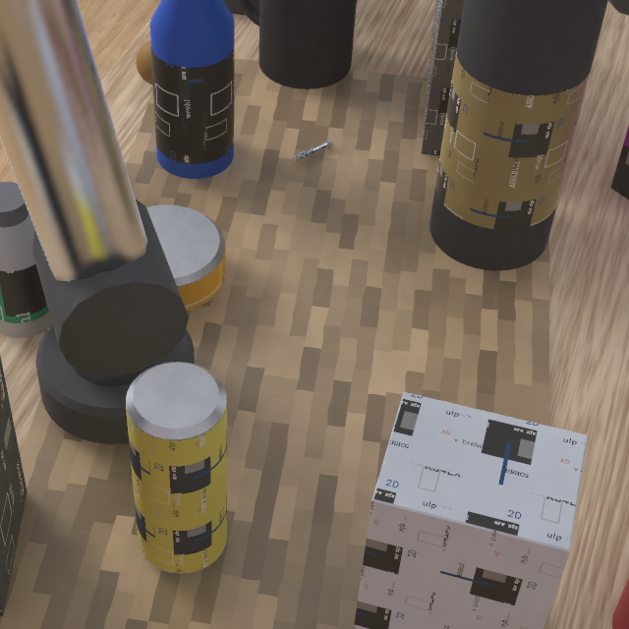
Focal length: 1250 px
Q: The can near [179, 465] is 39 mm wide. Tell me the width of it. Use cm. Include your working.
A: Actual span = 3.9 cm (from the question)
So the width is 3.9 cm.
